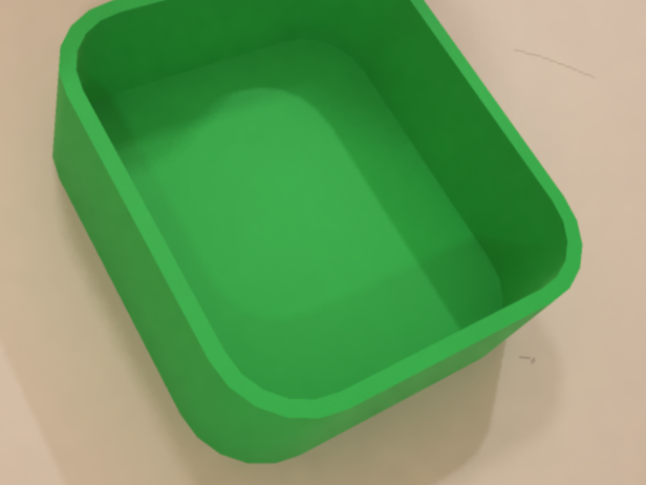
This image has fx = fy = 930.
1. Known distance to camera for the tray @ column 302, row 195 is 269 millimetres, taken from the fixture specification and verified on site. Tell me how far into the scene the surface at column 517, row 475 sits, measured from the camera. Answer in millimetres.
252 millimetres.
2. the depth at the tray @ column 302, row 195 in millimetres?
269 millimetres.
